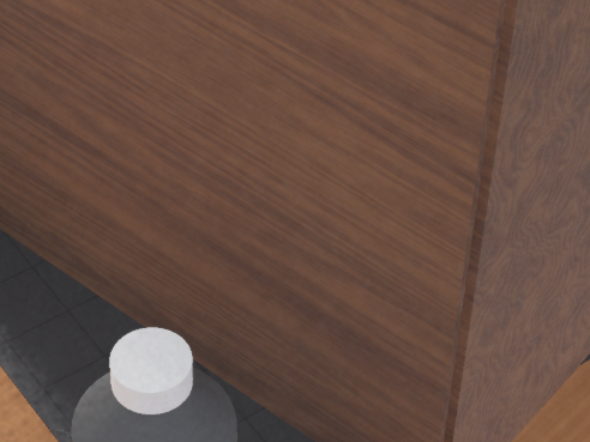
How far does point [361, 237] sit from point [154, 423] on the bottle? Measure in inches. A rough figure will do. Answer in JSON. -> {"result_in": 4}
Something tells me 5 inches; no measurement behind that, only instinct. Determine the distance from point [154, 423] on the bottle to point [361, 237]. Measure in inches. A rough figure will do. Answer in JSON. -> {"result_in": 4}
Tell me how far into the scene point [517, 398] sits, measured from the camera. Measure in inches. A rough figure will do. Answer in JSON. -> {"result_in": 32}
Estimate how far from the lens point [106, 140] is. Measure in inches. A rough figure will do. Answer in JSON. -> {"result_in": 31}
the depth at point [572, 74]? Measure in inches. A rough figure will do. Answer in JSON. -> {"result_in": 26}
